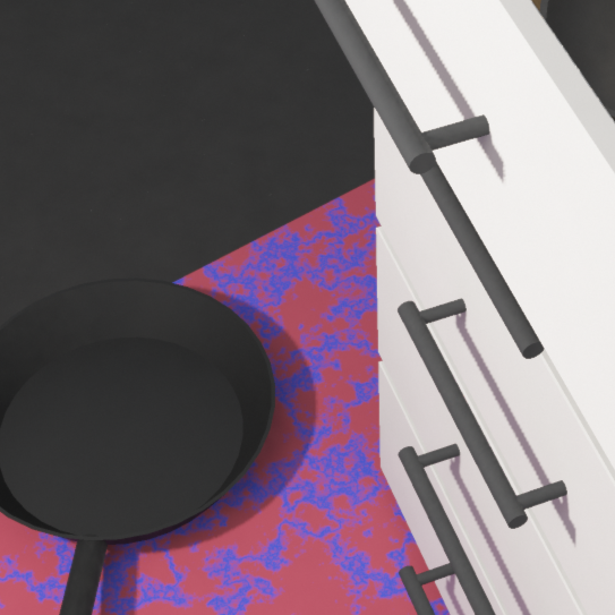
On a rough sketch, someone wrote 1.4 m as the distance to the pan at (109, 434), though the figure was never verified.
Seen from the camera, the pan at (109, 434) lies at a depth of 1.346 m.
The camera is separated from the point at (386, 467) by 1.29 m.
